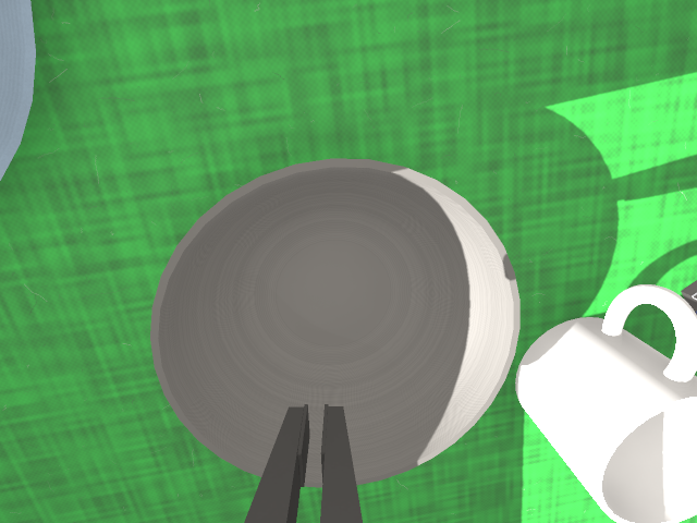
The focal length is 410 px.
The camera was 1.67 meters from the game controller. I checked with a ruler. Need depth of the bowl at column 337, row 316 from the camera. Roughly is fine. About 0.23 meters
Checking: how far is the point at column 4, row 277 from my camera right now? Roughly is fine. About 0.2 meters
